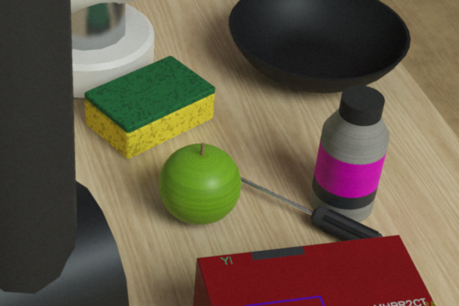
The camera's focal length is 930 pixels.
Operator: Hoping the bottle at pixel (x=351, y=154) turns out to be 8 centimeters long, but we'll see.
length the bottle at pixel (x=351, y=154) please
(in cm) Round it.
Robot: ~9 centimeters
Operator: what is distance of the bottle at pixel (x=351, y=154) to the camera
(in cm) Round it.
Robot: ~64 centimeters
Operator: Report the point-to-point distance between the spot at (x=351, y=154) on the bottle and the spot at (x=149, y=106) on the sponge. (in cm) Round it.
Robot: ~17 centimeters
